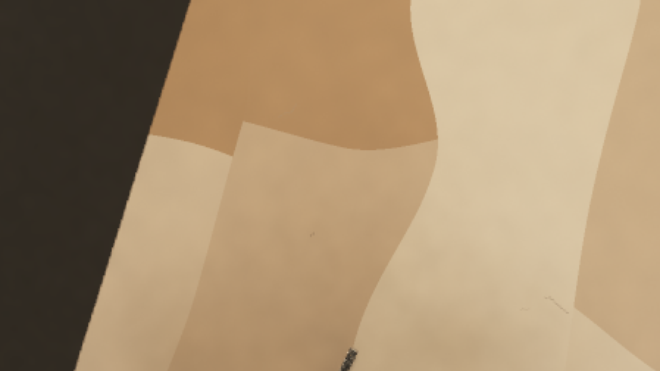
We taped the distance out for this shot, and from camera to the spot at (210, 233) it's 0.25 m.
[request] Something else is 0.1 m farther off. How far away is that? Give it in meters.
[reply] Going by the figure you gave, it's 0.35 m.
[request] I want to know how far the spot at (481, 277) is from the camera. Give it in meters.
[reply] It's 0.22 m away.
